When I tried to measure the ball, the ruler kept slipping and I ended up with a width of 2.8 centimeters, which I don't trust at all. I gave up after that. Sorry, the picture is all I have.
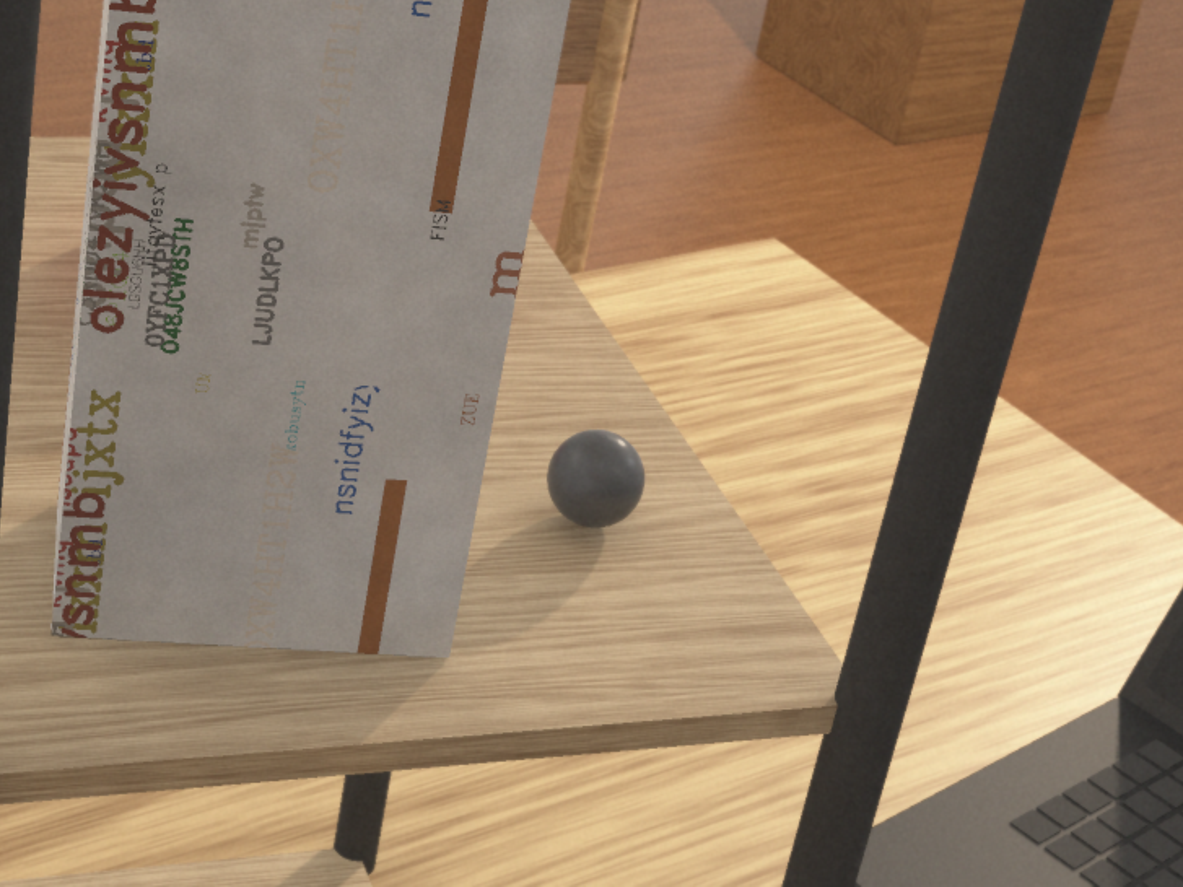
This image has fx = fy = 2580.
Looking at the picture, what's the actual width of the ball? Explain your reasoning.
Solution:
Distance from the camera ≈ 66.4 cm
Opposite edges: (547, 478), (643, 478)
Apparent size = 643 - 547 = 96 px
True size = distance from the camera * apparent size / focal length = 66.4 * 96 / 2580 = 2.5 cm
